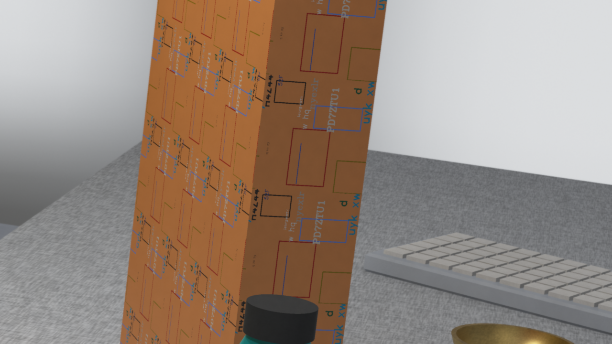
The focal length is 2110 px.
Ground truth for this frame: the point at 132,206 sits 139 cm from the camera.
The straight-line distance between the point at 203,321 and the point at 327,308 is 6 cm.
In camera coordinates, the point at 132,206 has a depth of 139 cm.
